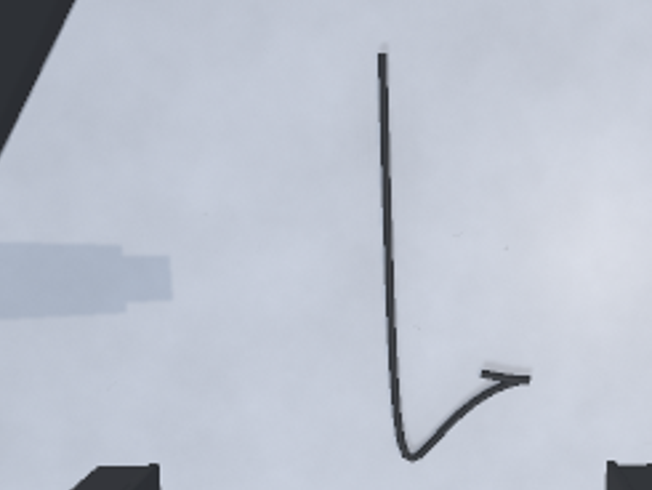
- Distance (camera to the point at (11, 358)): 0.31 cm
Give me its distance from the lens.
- I think there's been a mix-up: it looks like 46.2 cm, not 0.31 cm.
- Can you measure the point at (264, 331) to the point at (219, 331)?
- 2.5 cm
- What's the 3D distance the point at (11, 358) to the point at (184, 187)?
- 13.4 cm
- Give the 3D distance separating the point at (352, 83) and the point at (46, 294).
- 20.3 cm
